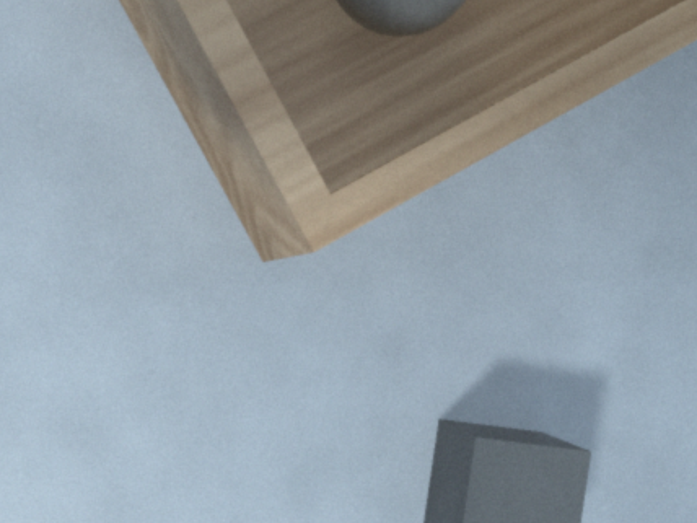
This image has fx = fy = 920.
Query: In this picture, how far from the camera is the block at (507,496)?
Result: Somewhere near 23.3 centimetres.
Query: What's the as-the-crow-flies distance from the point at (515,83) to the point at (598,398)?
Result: 9.5 centimetres or so.
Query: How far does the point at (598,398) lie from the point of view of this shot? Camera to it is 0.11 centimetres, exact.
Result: 0.11 centimetres can't be right. It looks like about 27.2 centimetres.
